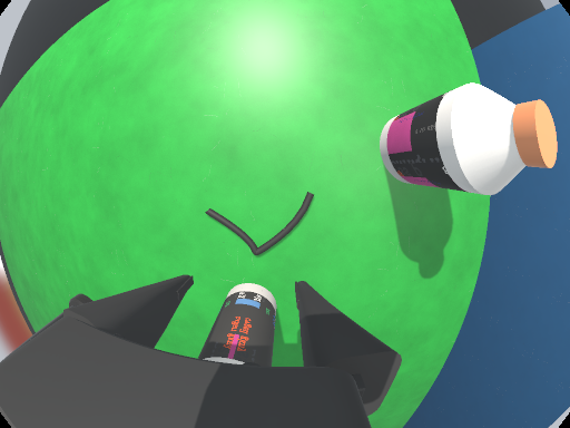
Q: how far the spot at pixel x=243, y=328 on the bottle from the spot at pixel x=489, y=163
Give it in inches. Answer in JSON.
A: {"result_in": 6.8}
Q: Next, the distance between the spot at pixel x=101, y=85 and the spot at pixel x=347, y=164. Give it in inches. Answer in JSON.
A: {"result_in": 11.4}
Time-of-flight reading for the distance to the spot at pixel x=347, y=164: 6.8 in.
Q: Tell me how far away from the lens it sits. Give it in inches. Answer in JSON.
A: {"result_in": 6.8}
